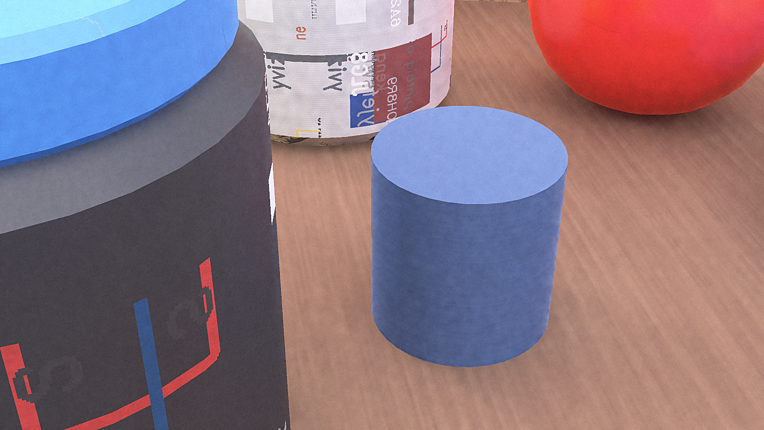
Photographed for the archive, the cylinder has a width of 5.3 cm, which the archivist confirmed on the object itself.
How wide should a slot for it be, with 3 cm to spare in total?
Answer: That would be 8.3 cm.
